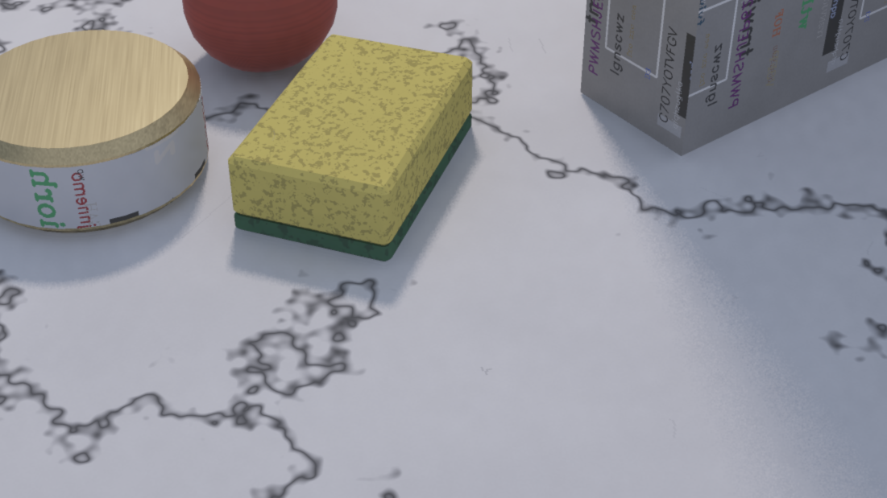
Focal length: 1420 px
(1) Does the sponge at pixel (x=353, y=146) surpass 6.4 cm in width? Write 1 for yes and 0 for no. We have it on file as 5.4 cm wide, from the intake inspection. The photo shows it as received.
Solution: 0
